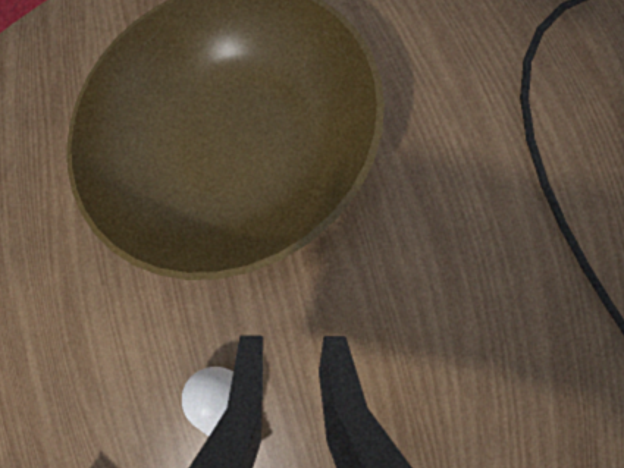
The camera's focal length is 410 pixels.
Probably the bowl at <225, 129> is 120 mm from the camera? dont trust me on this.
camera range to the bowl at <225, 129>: 207 mm
